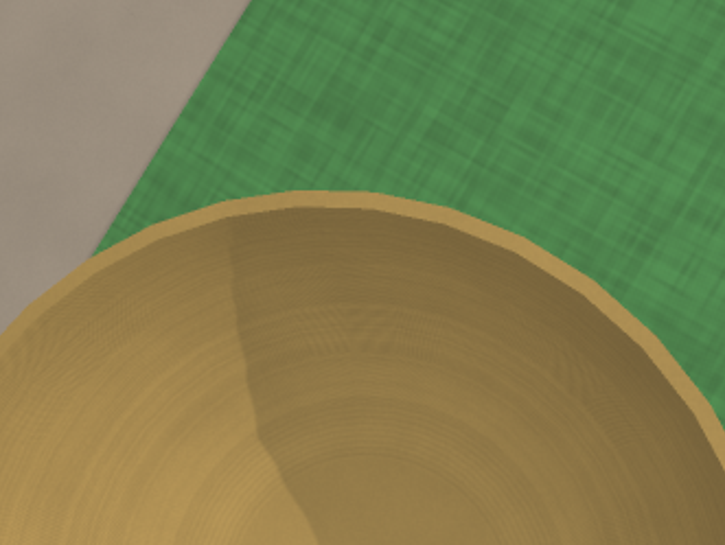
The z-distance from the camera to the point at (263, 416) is 222 mm.
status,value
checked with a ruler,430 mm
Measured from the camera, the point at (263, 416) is 430 mm away.
